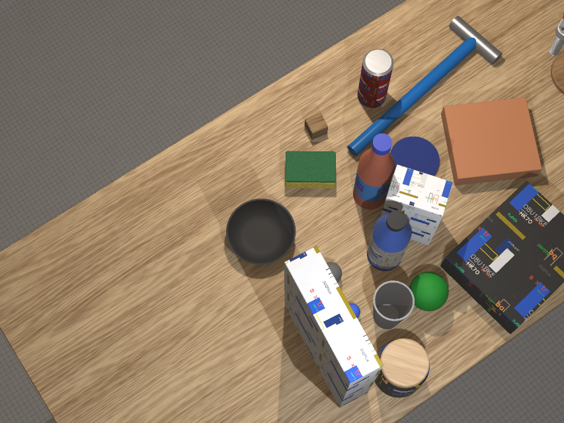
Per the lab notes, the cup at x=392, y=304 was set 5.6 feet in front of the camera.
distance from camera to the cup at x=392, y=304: 5.6 feet
